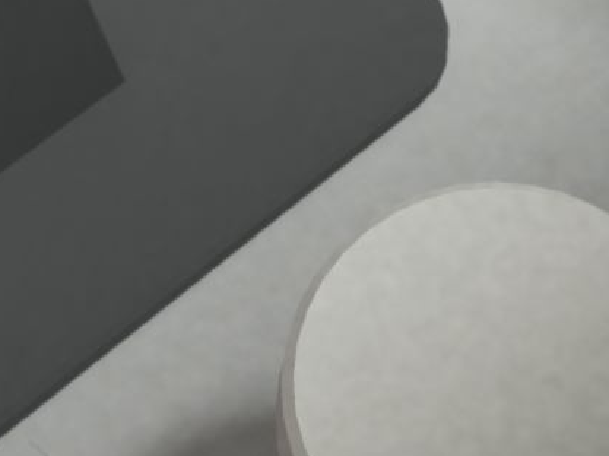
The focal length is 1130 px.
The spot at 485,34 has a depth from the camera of 32.5 centimeters.
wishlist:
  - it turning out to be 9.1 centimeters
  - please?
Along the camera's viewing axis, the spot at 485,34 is 32.5 centimeters out.
